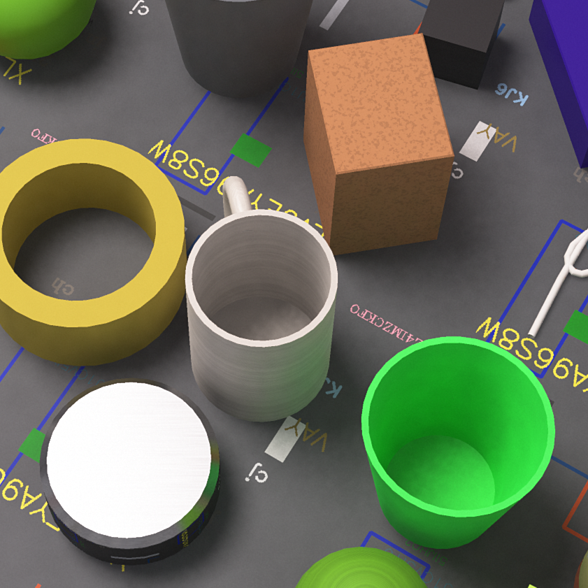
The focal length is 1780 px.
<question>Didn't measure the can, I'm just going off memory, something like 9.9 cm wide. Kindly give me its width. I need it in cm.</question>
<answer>8.4 cm</answer>
